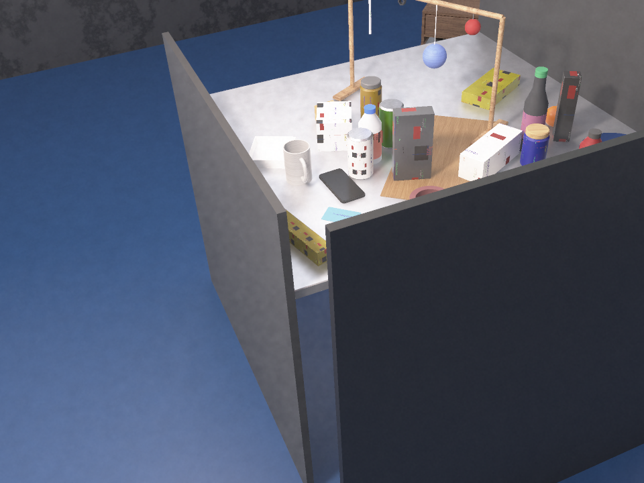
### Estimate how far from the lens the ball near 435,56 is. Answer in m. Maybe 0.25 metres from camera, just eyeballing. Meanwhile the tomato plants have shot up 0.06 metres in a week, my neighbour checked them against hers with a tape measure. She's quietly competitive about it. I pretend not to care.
around 1.92 metres

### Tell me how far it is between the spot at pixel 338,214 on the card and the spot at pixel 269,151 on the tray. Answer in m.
around 0.35 metres

